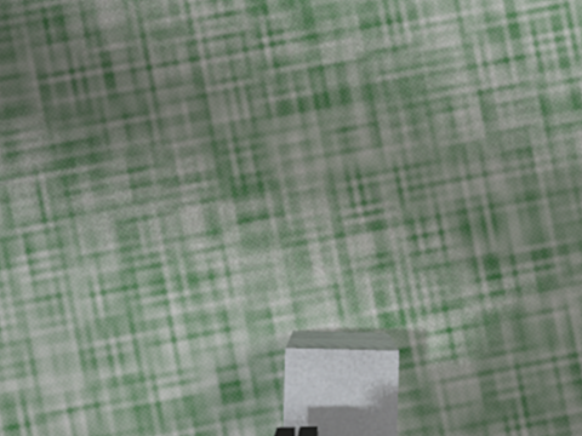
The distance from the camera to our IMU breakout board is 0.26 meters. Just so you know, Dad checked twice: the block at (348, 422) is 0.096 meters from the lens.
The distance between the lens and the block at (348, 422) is 0.096 meters.
